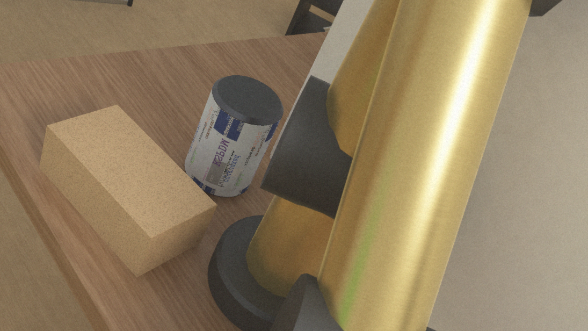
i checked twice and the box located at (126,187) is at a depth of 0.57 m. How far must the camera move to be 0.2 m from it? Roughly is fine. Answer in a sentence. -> It works out to 0.37 m.
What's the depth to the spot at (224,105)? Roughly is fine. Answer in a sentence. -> The distance from the camera to the spot at (224,105) is 0.62 m.
